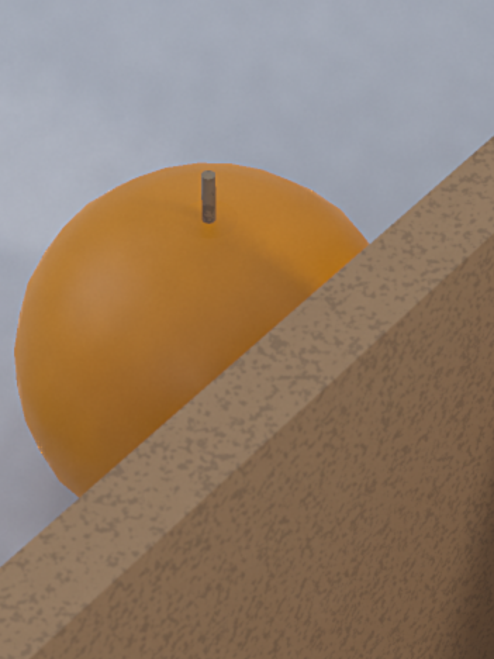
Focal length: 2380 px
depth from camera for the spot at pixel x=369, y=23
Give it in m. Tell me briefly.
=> Relative to the camera, the spot at pixel x=369, y=23 sits at a depth of 0.577 m.
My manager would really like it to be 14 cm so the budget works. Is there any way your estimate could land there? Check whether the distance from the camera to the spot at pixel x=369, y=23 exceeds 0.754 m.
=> no
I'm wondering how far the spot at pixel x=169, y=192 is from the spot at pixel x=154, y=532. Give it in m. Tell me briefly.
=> From the spot at pixel x=154, y=532 to the spot at pixel x=169, y=192 it is 0.141 m.
